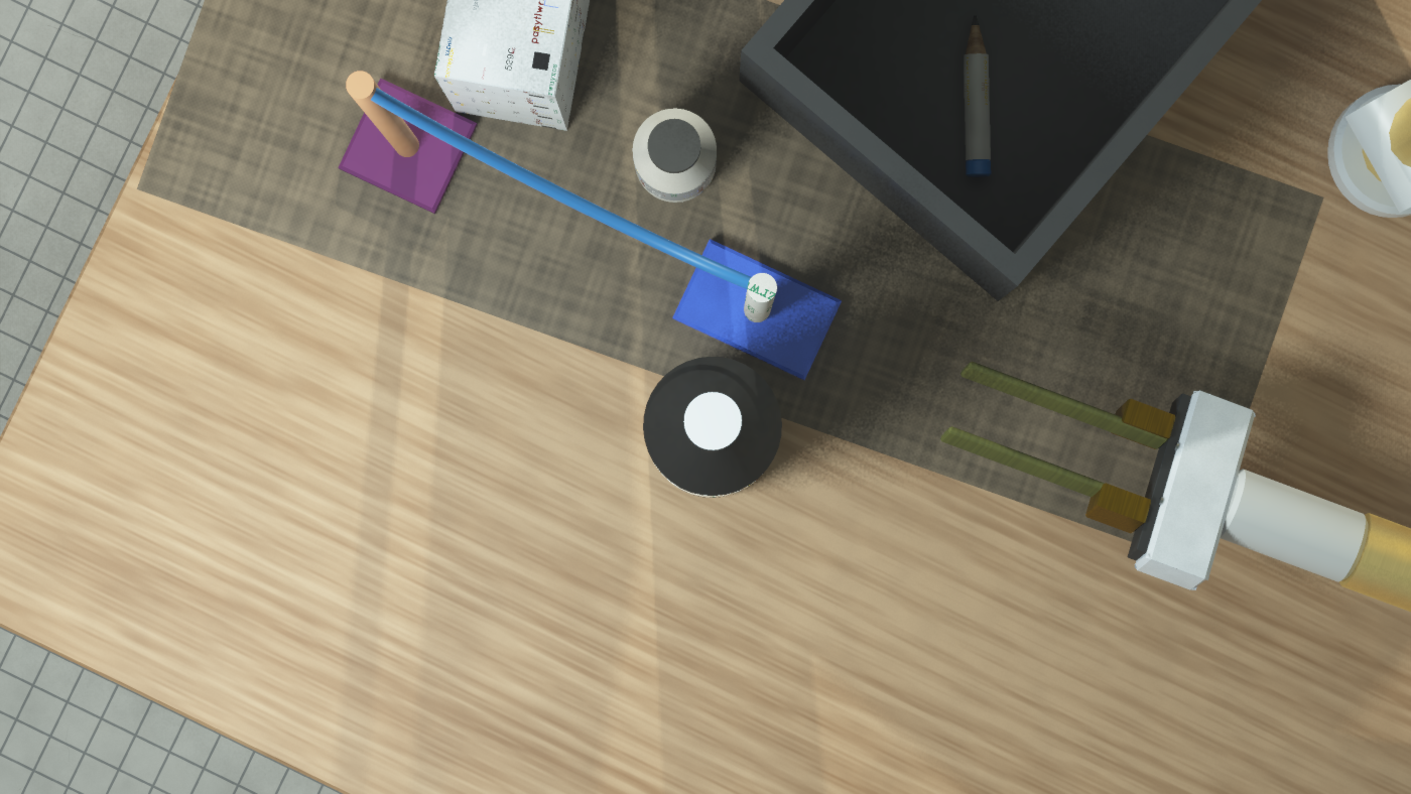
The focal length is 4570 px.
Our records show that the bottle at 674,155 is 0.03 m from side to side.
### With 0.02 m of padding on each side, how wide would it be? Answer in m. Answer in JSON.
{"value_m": 0.07}

